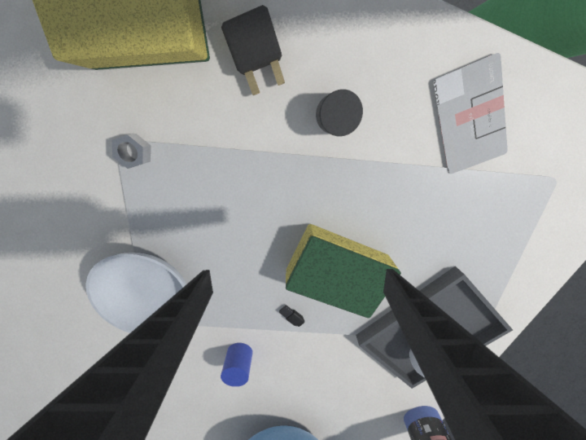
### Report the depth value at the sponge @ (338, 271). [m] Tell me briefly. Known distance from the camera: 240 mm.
Depth: 0.24 m.

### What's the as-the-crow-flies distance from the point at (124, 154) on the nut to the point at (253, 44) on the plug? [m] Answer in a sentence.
It comes to 0.147 m.

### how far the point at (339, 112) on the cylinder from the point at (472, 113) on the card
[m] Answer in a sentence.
I get 0.125 m.

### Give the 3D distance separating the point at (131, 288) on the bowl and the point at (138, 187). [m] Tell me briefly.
0.12 m

